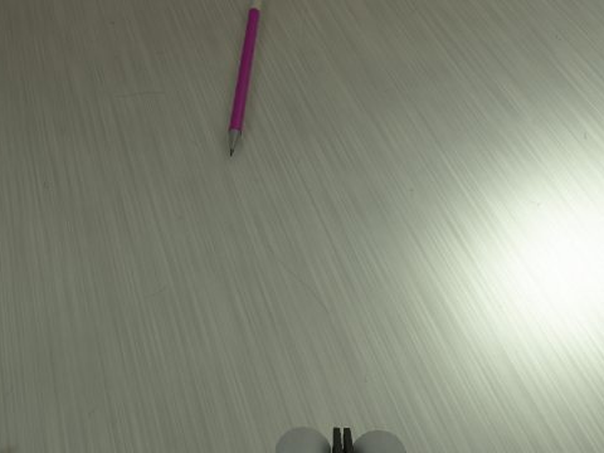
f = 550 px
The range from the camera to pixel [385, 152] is 30.2 cm.
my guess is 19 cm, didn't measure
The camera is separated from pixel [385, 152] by 30.2 cm.
